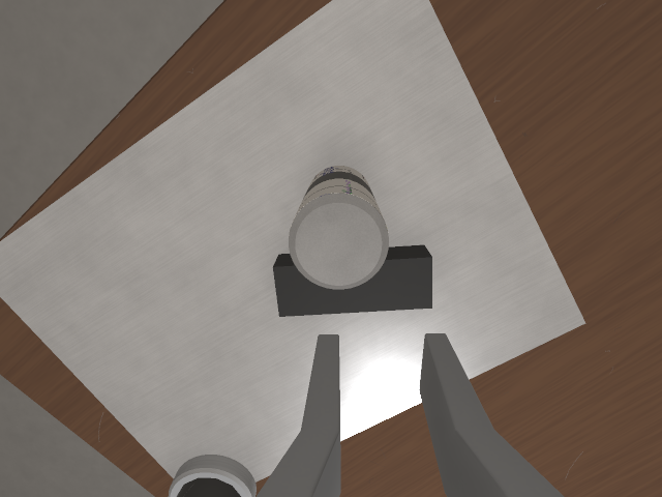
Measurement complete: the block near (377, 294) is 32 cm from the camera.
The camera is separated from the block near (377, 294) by 32 cm.
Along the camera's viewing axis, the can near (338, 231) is 20 cm out.
